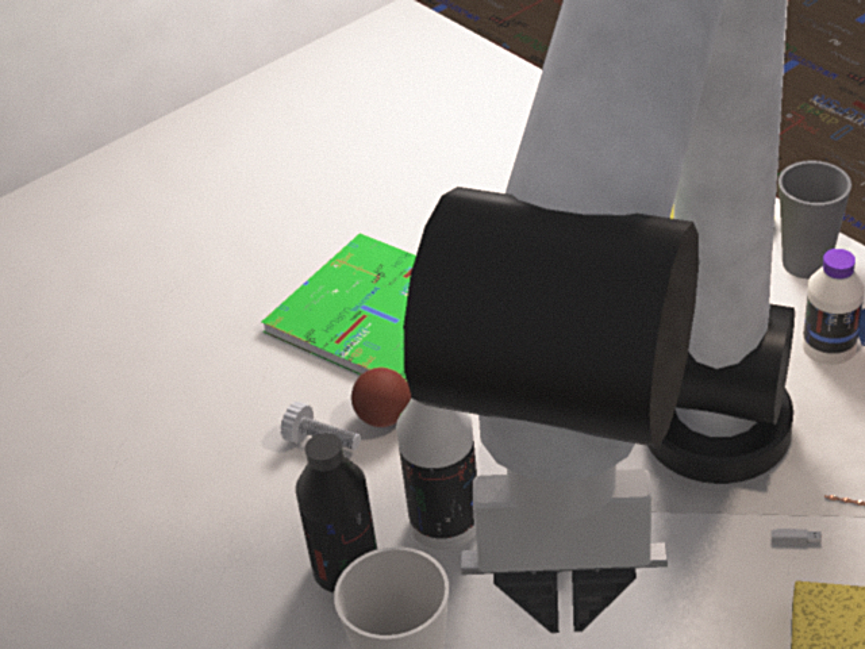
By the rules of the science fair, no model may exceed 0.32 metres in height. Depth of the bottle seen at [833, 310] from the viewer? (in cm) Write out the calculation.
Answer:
Physical size: about 5.4 cm
Endpoints: (806, 303), (862, 310)
Apparent size = sqrt((862 - 806)^2 + (310 - 303)^2) = 56 px
Focal length: about 1560 px
Depth = focal length * physical size / apparent size = 1560 * 5.4 / 56 = 150.4 cm
